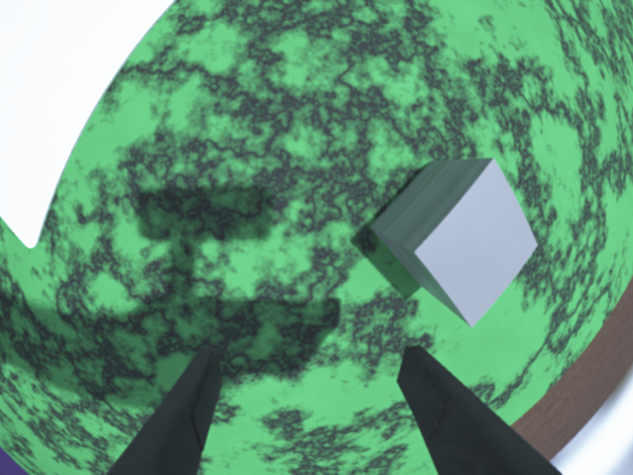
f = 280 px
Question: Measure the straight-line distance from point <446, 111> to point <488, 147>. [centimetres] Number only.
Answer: 3.4

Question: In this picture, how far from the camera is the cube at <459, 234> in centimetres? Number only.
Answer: 9

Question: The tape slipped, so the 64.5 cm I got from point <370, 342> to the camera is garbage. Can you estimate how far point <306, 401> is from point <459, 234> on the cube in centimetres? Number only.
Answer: 13.2

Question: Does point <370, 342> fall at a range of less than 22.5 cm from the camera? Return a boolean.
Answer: True

